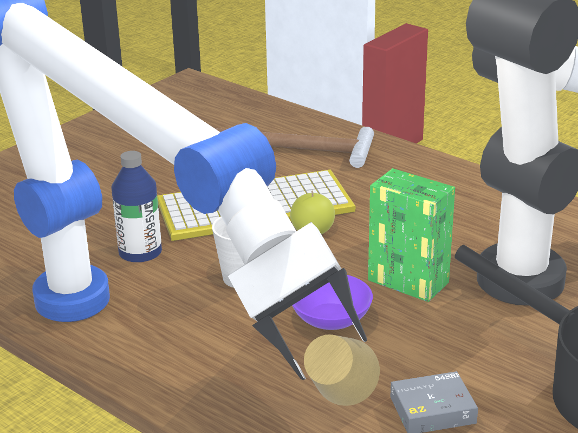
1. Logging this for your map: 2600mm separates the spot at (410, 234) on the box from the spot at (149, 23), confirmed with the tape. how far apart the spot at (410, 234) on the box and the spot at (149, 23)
2600mm.
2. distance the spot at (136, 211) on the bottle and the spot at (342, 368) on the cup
466mm.
